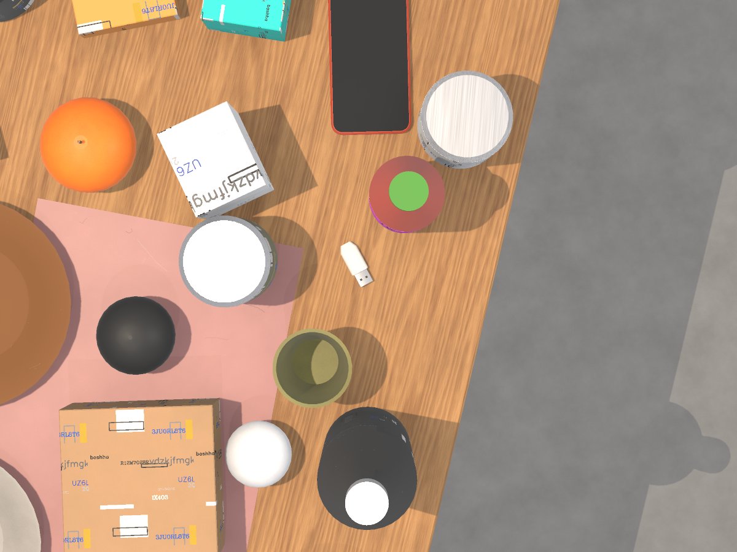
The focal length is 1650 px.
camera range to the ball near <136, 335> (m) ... 1.37
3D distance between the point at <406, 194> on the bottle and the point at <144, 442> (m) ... 0.32
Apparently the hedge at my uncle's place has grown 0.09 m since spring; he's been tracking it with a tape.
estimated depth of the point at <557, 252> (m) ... 2.33
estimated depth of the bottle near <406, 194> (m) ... 1.24
